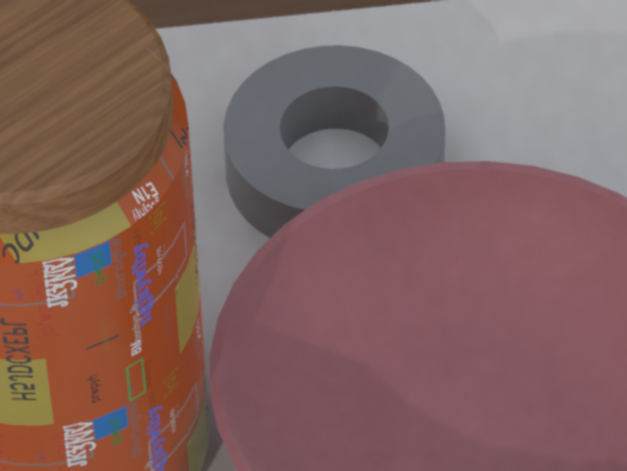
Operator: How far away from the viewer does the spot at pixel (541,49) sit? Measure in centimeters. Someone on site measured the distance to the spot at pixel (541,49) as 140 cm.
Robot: 140
